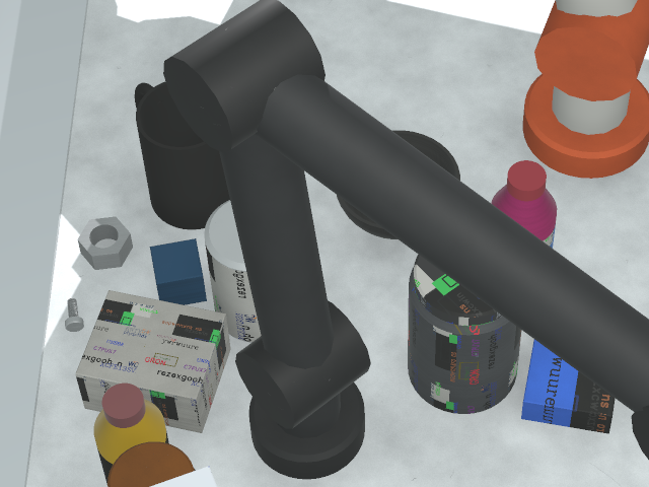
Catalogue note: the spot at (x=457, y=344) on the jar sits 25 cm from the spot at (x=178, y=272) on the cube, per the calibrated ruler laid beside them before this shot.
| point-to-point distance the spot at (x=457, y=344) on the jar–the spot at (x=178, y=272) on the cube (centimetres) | 25 |
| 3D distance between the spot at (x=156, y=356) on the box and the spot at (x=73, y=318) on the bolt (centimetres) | 10 |
